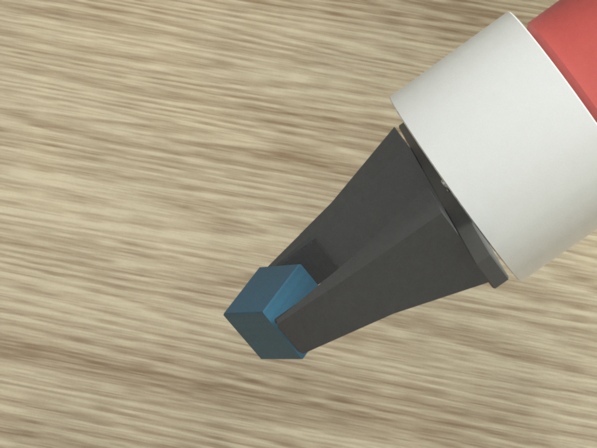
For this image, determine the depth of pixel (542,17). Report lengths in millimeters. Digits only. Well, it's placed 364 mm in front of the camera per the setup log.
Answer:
364
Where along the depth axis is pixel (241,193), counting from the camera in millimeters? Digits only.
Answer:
566
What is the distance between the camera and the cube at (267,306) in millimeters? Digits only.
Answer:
371
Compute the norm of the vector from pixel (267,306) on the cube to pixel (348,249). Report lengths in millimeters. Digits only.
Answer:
34
